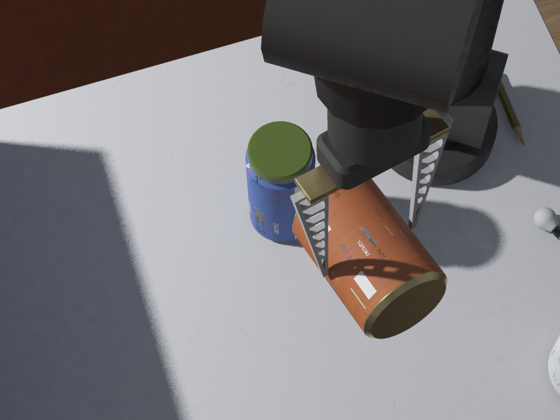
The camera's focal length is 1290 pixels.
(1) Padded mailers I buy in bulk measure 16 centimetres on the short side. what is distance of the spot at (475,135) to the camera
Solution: 129.4 centimetres
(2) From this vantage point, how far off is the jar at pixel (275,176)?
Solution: 123 centimetres
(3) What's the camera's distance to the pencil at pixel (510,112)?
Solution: 141.9 centimetres
